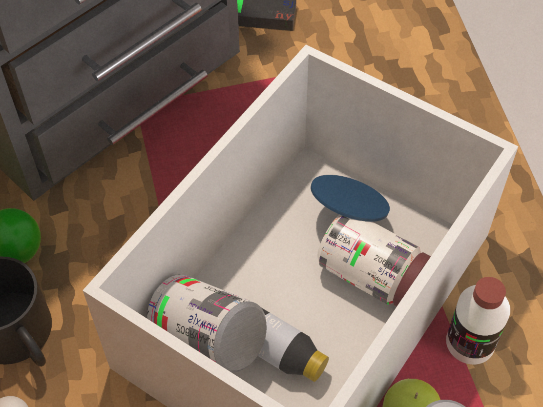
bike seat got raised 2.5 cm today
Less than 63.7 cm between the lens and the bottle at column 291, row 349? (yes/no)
No

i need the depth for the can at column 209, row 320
The camera is separated from the can at column 209, row 320 by 90.5 cm.

